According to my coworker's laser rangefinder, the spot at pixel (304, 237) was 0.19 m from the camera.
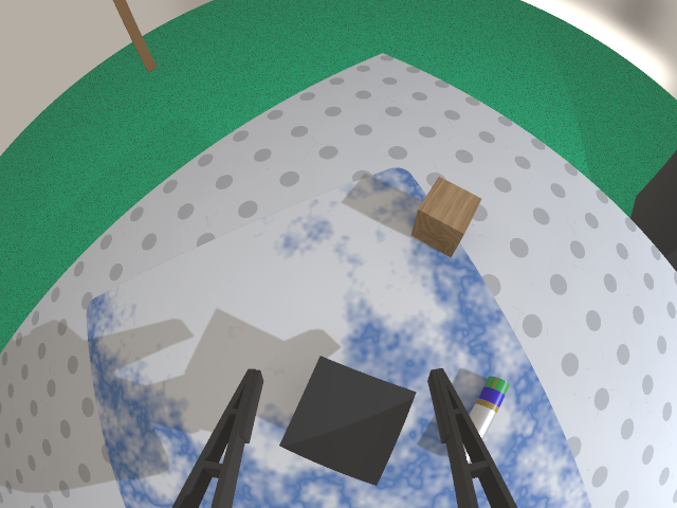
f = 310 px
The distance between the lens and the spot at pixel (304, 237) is 0.19 m.
